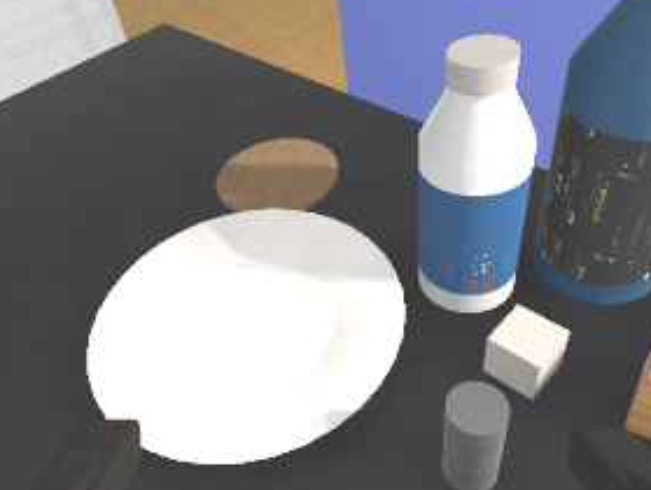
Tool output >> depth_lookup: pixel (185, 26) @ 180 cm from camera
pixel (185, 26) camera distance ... 180 cm.
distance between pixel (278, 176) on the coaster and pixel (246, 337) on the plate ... 11.2 cm.
